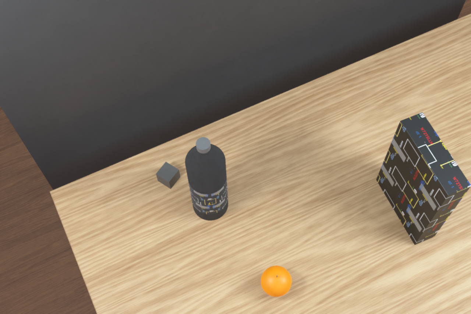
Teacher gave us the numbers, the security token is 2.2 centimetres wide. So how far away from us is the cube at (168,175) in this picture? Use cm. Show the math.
Actual size ~ 5.2 cm
Opposite edges: (160, 168), (176, 181)
Size in the image = sqrt((176 - 160)**2 + (181 - 168)**2) = 21 px
Focal length ~ 640 px
Depth = focal length * actual size / size in the image = 640 * 5.2 / 21 = 158.5 cm
